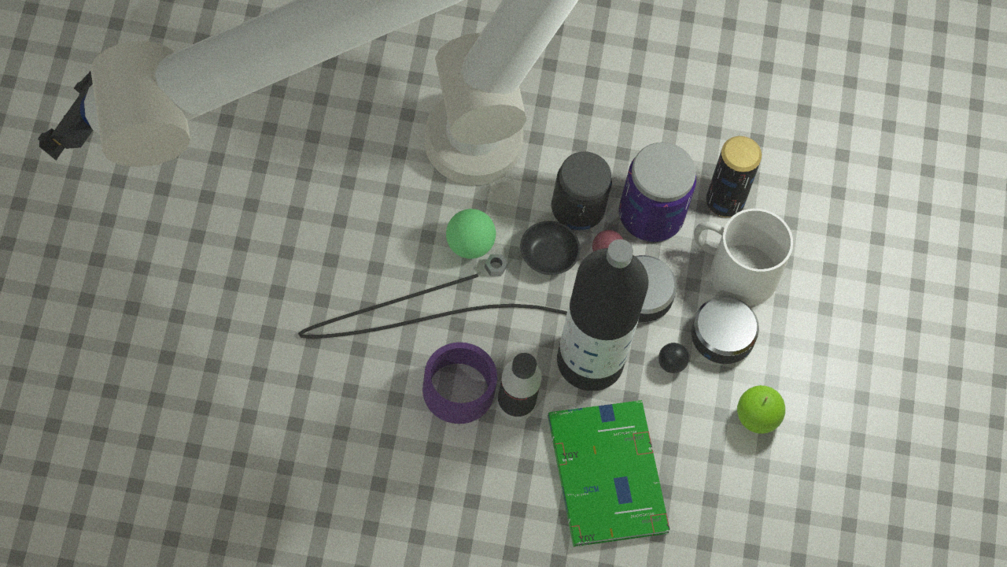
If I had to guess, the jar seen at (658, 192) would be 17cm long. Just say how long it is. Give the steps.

Depth ≈ 308.0 cm
Edges: (645, 240), (671, 143)
Apparent size = √((671 - 645)² + (240 - 143)²) = 100 px
Focal length ≈ 2350 px
Actual size = depth · apparent size / focal length = 308.0 · 100 / 2350 = 13.1 cm
